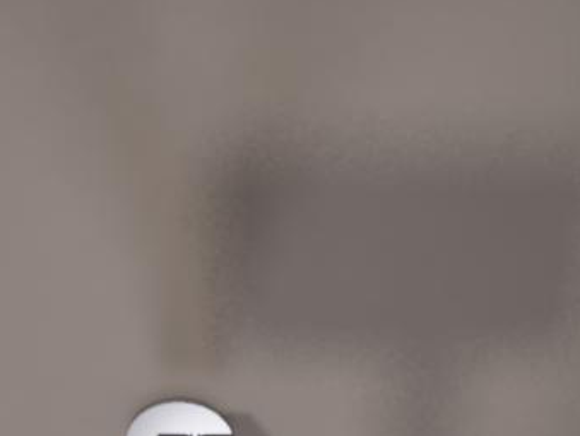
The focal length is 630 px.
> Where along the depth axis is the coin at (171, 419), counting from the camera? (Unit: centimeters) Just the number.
13.6
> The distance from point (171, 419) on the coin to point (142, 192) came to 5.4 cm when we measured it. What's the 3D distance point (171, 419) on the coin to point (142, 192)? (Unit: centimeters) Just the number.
5.4
